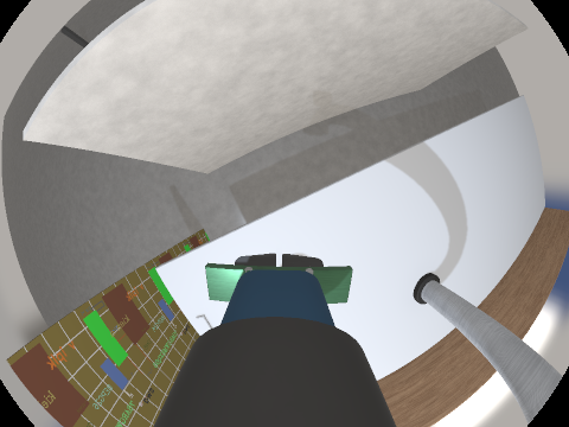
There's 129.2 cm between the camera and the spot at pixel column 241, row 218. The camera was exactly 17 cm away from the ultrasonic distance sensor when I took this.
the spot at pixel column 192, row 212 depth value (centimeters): 126.9
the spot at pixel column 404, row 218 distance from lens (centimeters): 41.8
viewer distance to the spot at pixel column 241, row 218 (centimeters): 129.2
